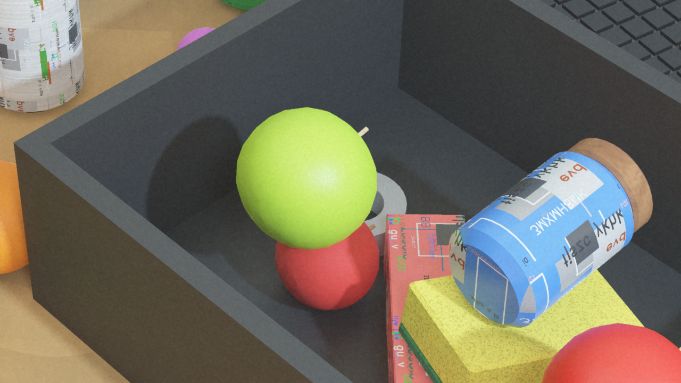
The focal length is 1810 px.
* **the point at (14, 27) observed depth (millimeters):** 1096
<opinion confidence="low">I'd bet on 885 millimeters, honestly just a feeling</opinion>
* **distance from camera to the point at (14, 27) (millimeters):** 1096
